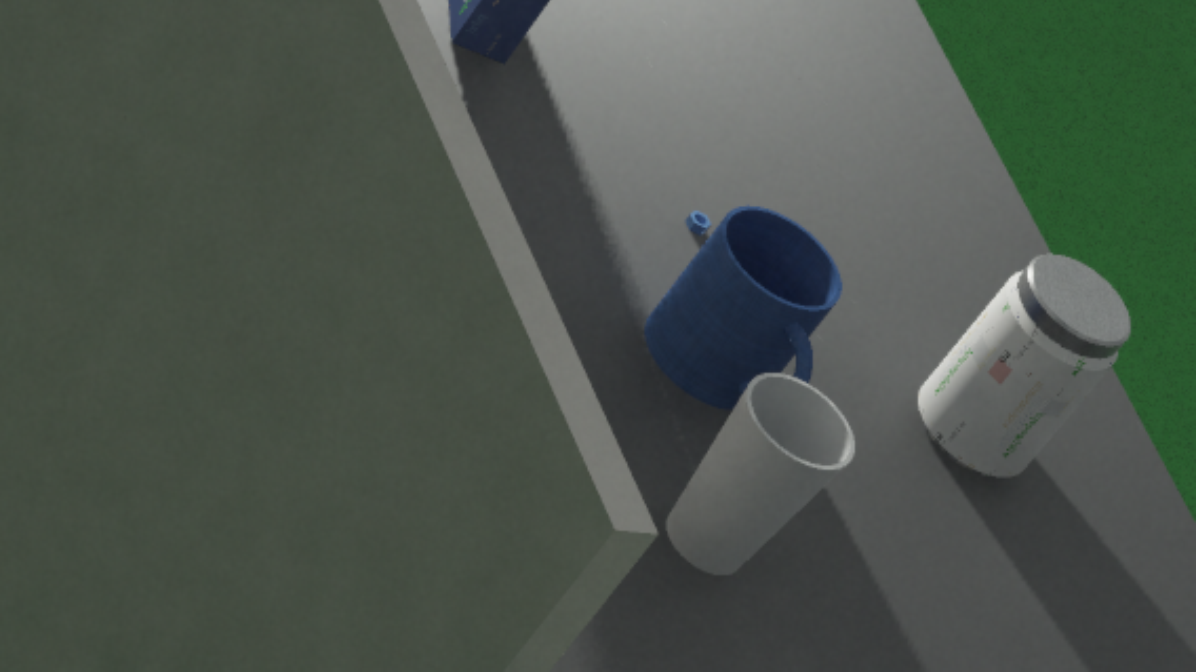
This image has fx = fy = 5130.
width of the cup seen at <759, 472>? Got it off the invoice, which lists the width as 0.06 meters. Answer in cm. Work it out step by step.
True size ≈ 6.0 cm (given)
Answer: 6.0 cm
